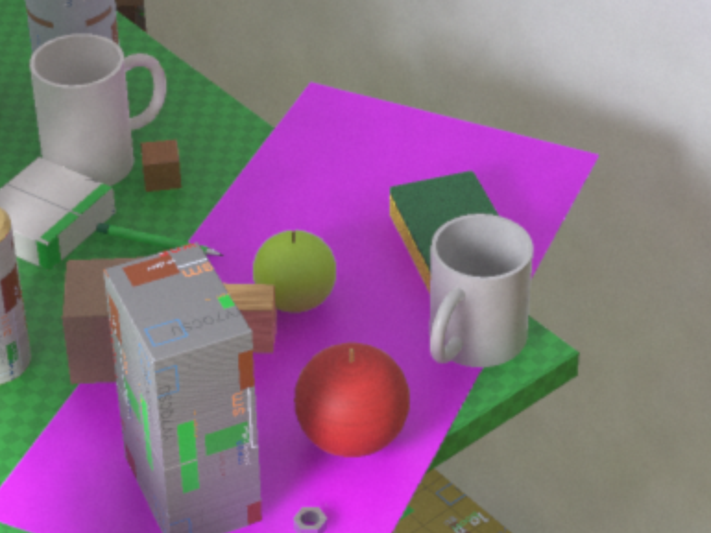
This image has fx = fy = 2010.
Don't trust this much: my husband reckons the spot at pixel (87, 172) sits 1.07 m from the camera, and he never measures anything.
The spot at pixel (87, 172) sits 1.59 m from the camera.
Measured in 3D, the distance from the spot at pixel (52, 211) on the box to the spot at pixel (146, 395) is 0.33 m.
